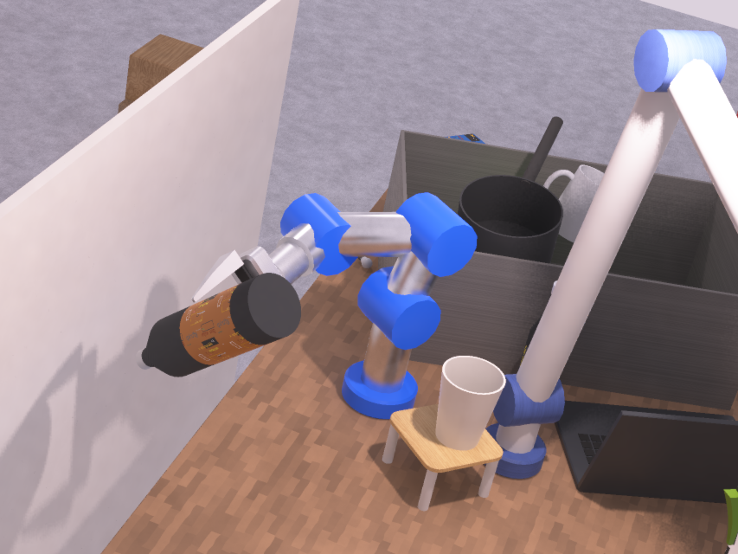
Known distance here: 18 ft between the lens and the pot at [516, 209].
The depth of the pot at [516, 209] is 18 ft.
